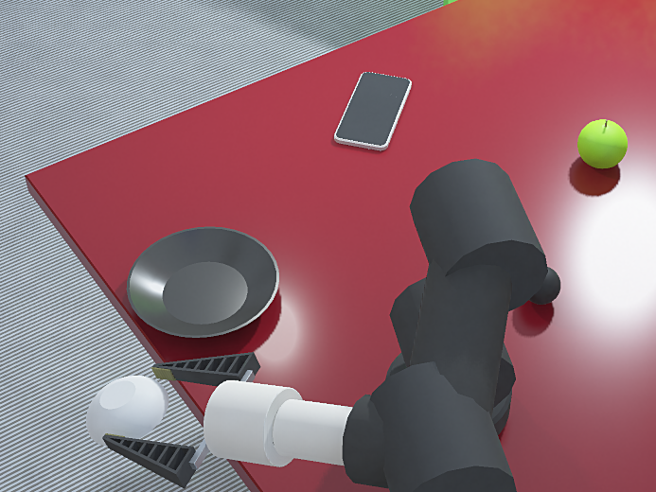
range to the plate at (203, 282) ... 143.1 cm
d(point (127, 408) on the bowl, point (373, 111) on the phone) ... 59.5 cm
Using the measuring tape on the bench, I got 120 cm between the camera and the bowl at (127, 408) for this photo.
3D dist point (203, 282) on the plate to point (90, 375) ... 78.5 cm
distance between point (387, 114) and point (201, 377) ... 55.3 cm
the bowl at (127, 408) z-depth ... 120 cm
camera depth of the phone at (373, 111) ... 164.7 cm
